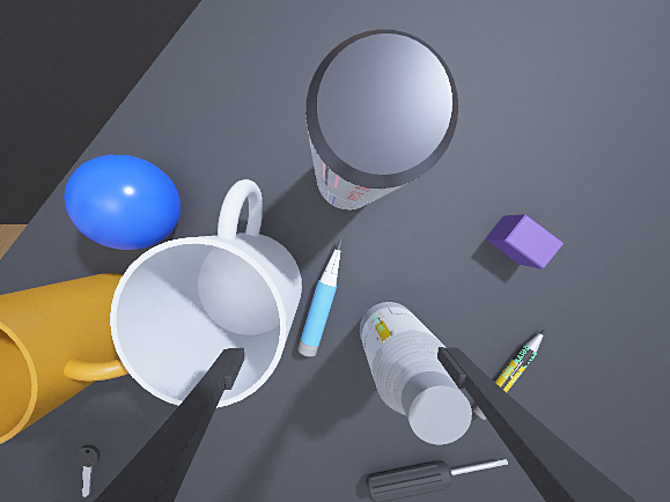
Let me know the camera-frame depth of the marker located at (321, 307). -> Depth: 21.6 cm.
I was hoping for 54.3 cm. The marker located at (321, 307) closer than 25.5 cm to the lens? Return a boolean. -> True
